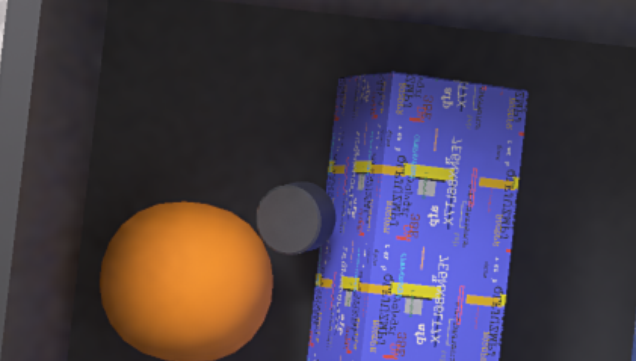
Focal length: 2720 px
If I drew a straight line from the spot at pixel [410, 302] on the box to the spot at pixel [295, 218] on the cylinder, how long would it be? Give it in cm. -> ~7 cm
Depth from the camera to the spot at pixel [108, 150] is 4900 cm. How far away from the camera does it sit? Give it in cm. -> I think there's been a mix-up: it looks like 127.1 cm, not 4900 cm.
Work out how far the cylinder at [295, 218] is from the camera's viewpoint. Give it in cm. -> Somewhere near 121.4 cm.
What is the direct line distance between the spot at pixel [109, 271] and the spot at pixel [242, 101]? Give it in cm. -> approx 11.3 cm
